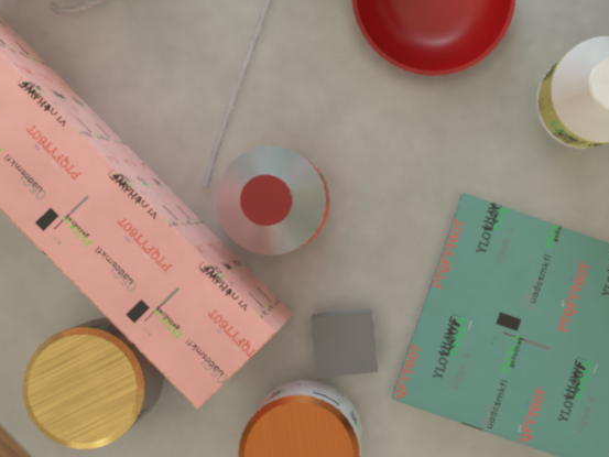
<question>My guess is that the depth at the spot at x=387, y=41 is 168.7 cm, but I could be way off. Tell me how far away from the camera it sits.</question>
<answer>About 121.8 cm.</answer>
